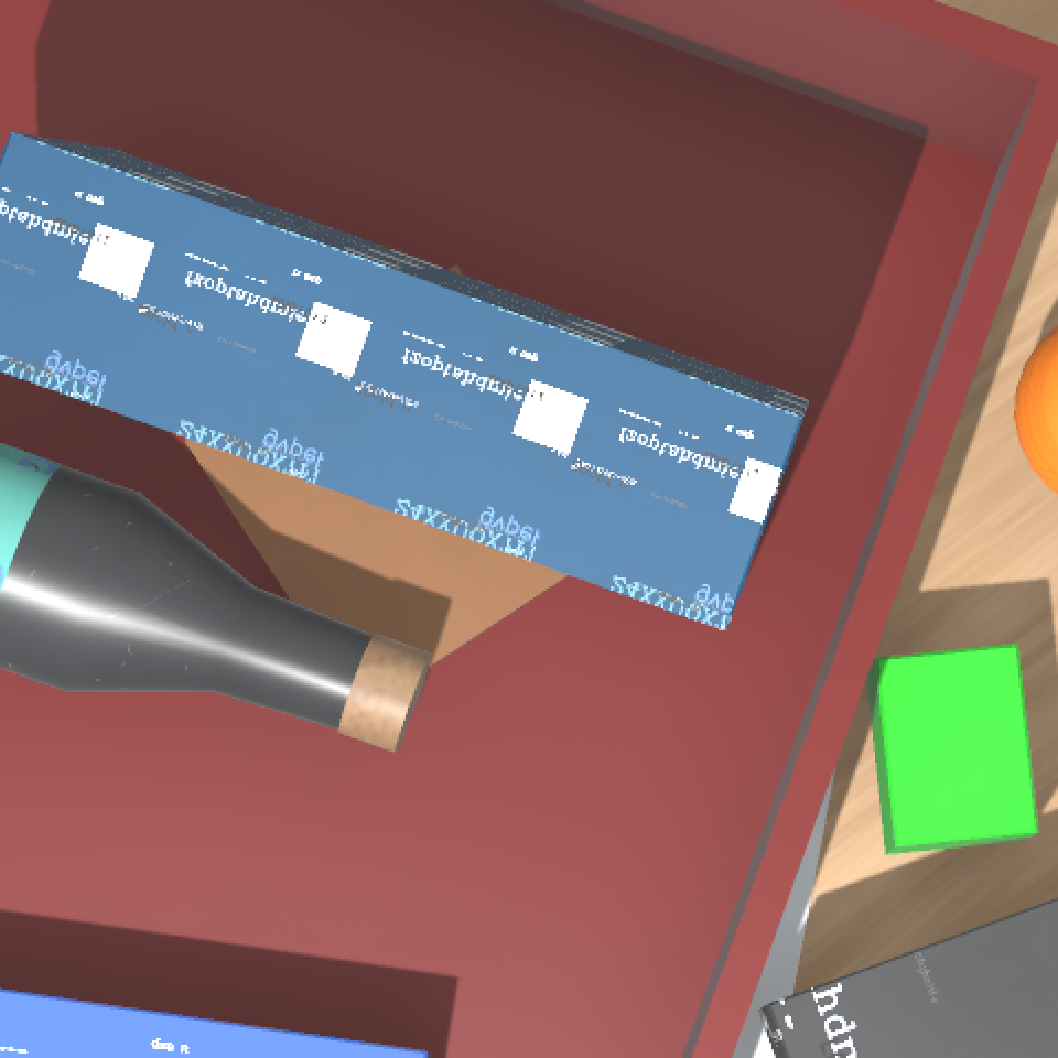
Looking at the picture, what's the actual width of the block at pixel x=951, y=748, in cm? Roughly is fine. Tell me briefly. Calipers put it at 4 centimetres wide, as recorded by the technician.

The block at pixel x=951, y=748 has a width of 4 centimetres.

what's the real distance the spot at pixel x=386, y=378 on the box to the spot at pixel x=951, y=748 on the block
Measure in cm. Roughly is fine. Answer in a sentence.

The Euclidean distance from the spot at pixel x=386, y=378 on the box to the spot at pixel x=951, y=748 on the block measures 20 centimetres.

